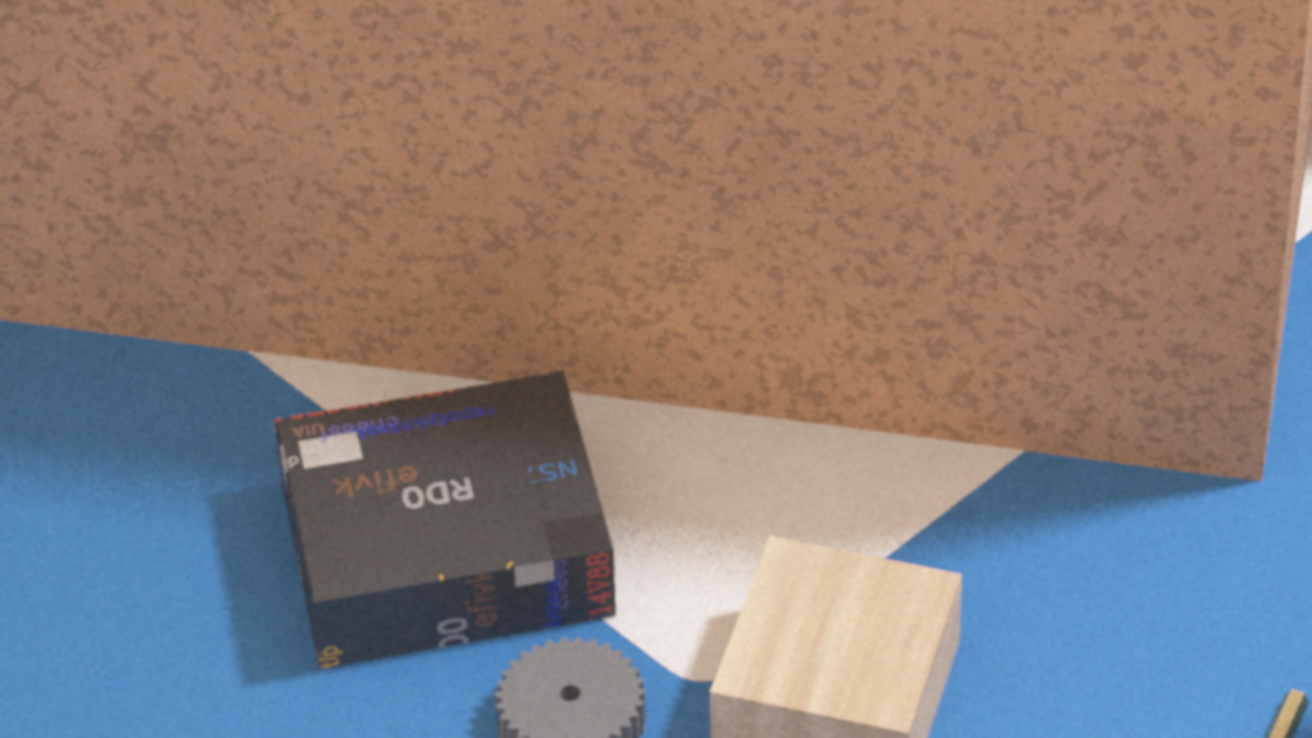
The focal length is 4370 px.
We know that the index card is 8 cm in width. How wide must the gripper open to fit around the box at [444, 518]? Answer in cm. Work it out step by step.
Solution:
Distance ≈ 121.1 cm
Endpoints: (293, 544), (596, 490)
Size in the image = √((596 − 293)² + (544 − 490)²) = 308 px
Physical size = distance × size in the image / focal length = 121.1 × 308 / 4370 = 8.5 cm
